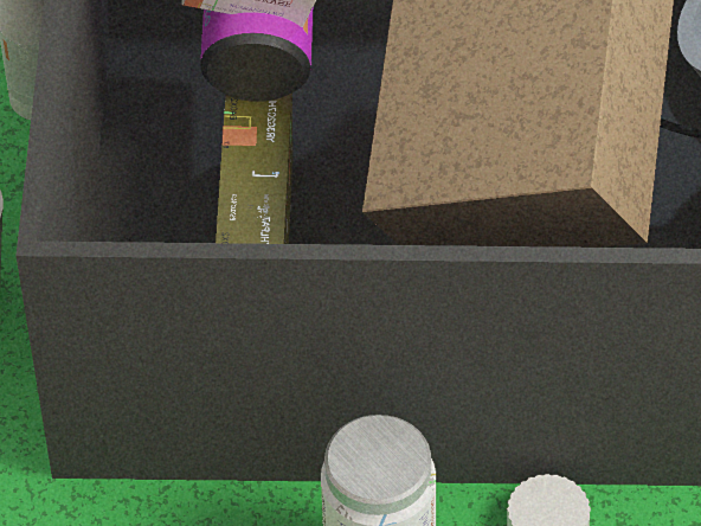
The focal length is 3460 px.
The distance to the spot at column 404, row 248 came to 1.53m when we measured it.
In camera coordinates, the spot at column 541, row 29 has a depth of 1.6m.
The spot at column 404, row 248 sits 1.53m from the camera.
